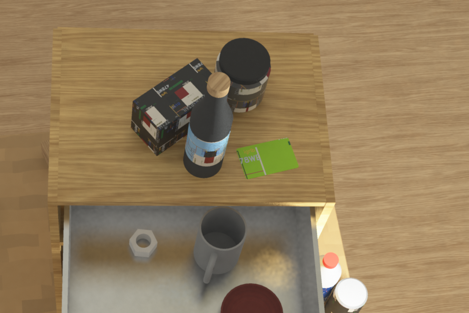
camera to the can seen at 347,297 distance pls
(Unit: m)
2.08 m
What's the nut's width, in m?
0.04 m
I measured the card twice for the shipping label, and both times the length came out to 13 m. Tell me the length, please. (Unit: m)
That 13 m doesn't fit this picture. I'd estimate 0.08 m.
